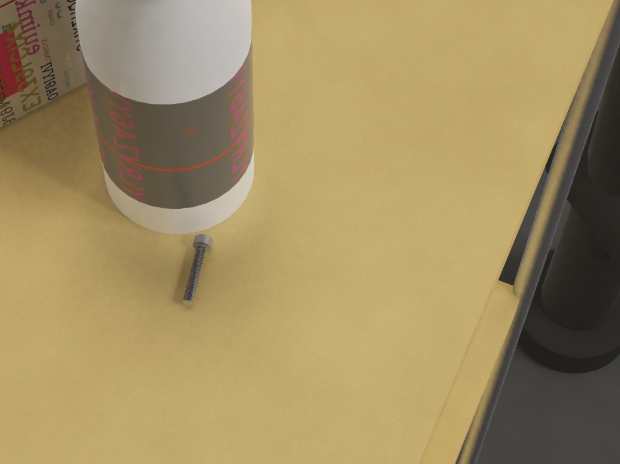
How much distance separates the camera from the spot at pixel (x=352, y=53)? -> About 47.6 cm
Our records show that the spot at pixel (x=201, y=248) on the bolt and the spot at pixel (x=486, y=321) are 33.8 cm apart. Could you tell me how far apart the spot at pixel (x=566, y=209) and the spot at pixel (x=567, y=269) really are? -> About 15.7 cm
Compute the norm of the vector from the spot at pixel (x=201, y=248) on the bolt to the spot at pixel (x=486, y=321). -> 33.8 cm
